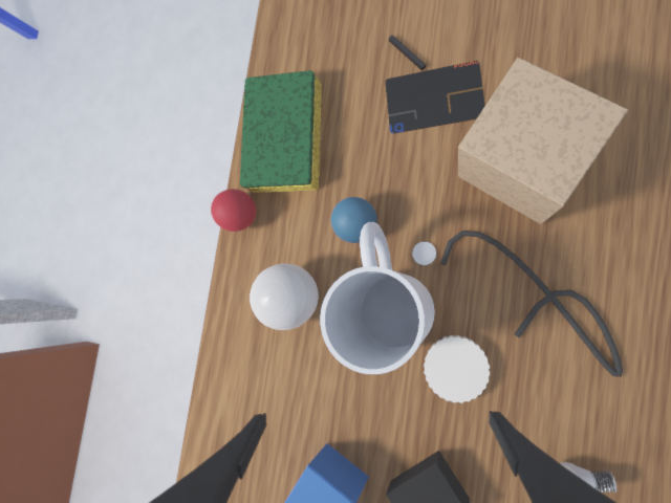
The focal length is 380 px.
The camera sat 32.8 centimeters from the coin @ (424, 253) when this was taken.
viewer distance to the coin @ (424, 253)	32.8 centimeters
